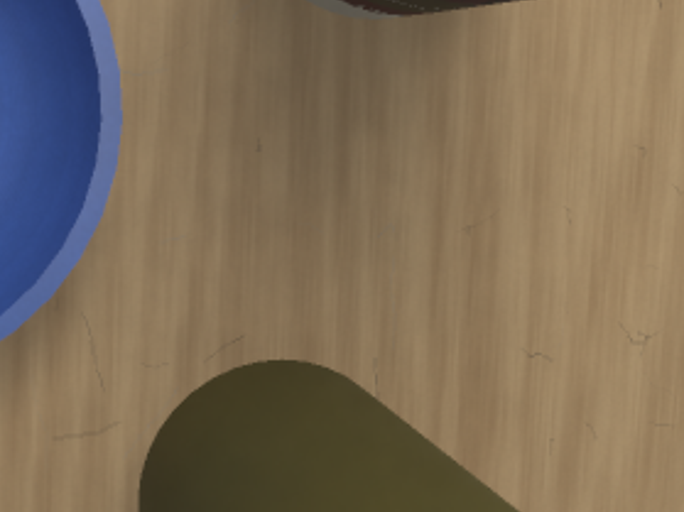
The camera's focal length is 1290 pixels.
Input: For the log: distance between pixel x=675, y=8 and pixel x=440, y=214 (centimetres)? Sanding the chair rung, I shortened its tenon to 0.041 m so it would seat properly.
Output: roughly 5.6 cm
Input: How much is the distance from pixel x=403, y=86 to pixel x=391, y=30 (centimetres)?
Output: roughly 1 cm
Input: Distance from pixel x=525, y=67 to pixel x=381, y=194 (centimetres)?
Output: roughly 3.4 cm
